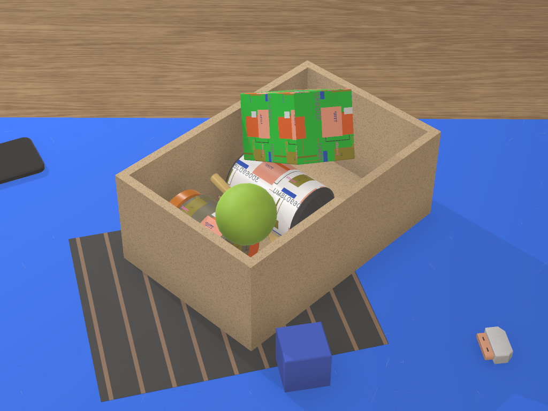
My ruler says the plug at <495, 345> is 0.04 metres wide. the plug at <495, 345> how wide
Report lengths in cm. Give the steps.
Physical size = 4.0 cm (as stated)
So the width is 4.0 cm.
